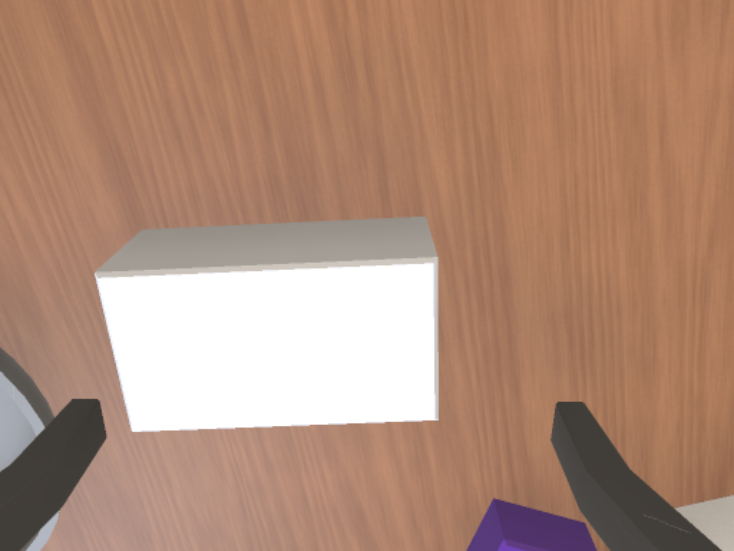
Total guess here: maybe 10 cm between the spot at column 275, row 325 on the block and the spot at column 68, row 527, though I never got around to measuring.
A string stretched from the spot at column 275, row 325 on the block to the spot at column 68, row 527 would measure 12 cm.
